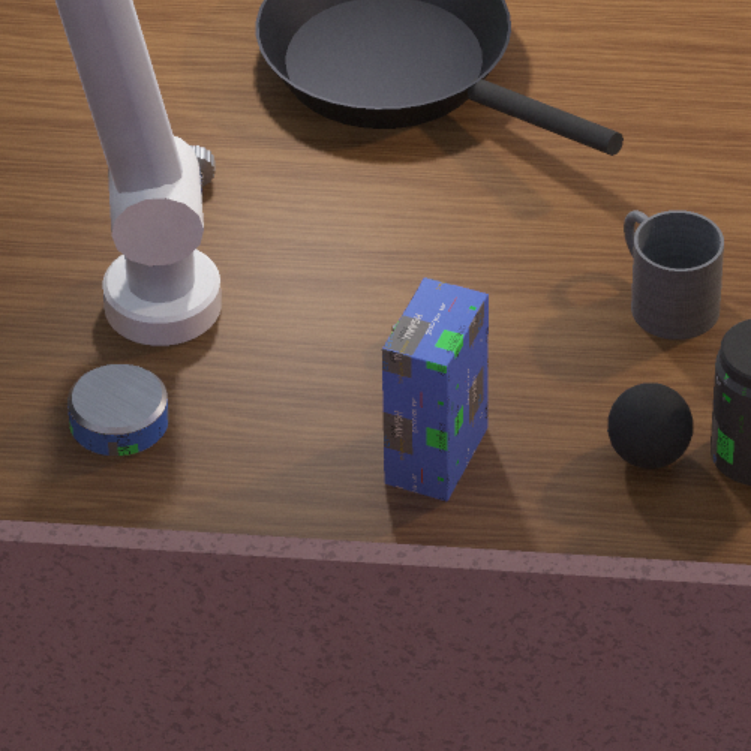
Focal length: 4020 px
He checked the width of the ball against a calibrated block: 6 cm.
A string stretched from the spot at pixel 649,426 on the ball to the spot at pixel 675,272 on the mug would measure 15 cm.
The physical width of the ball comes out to 6 cm.
